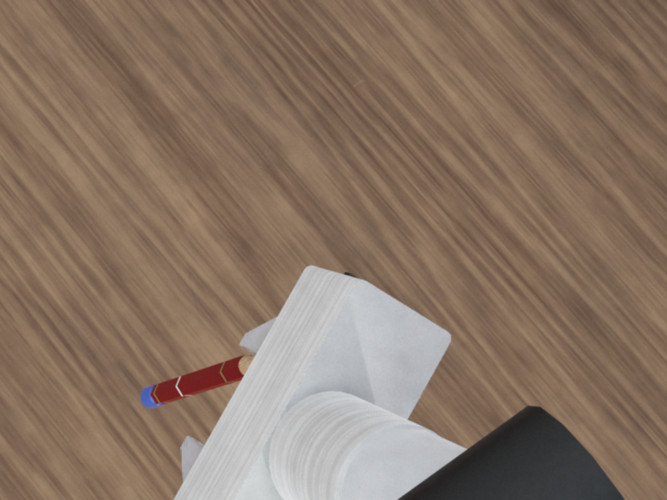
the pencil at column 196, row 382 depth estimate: 76.4 centimeters
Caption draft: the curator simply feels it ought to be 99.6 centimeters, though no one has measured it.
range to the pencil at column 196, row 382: 76.4 centimeters
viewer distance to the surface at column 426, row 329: 63.8 centimeters
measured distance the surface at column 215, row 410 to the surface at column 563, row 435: 61.3 centimeters
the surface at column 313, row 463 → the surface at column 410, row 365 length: 7.5 centimeters
